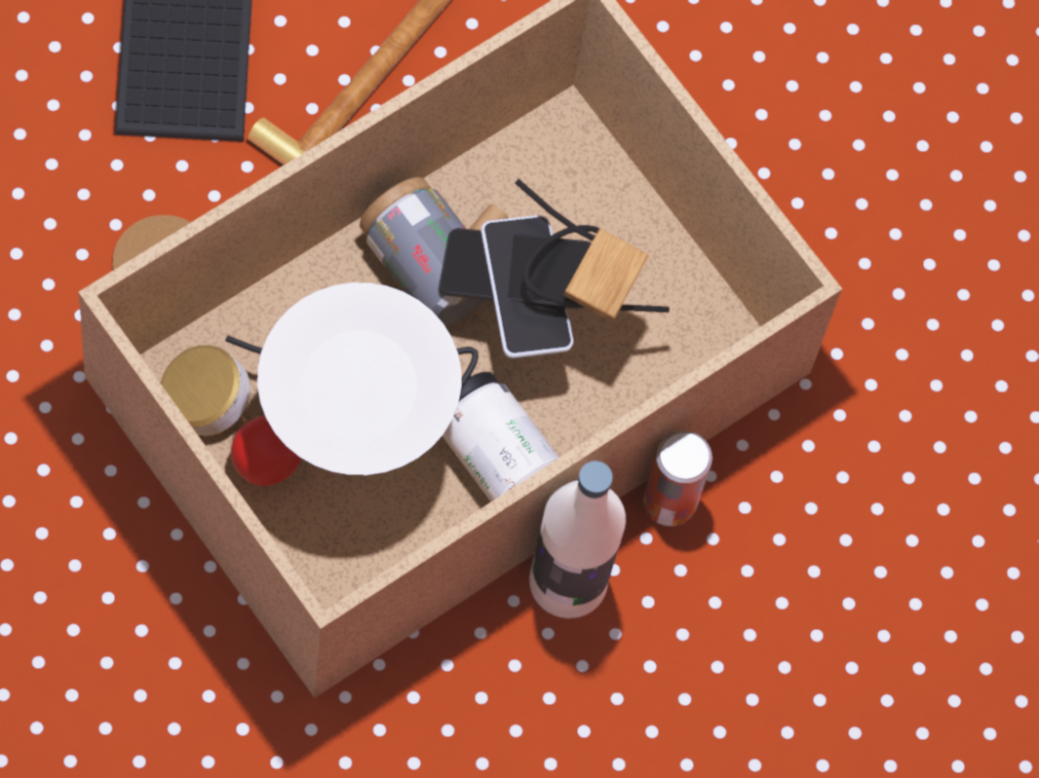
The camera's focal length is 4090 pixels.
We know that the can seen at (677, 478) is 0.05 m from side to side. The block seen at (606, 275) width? roughly 0.05 m
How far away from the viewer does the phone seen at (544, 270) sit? roughly 3.82 m
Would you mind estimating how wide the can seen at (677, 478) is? 0.05 m
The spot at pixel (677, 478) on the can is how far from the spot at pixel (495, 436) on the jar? roughly 0.18 m
